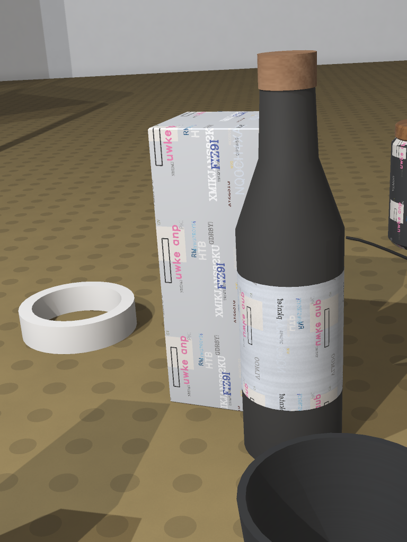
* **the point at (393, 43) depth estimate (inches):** 112.3
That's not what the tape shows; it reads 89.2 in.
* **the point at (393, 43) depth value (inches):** 89.2
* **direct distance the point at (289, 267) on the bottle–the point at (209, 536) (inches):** 4.5
